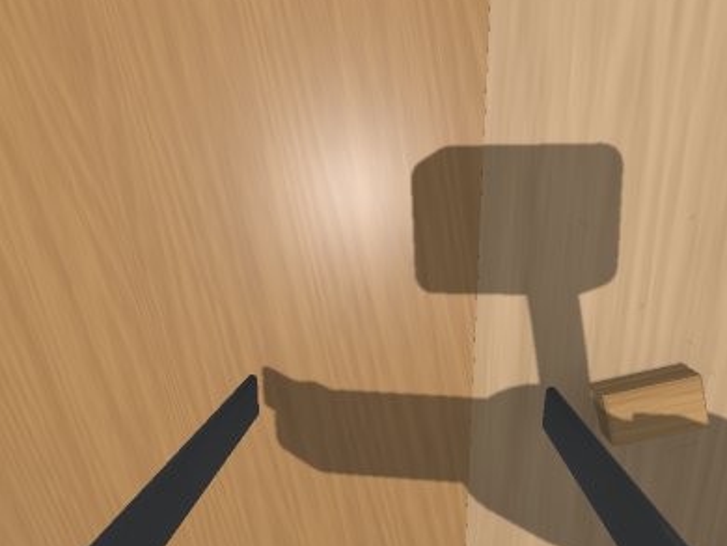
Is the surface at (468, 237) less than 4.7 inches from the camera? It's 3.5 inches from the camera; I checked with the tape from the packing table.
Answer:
Yes.
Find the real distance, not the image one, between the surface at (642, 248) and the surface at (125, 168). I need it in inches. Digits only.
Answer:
4.9
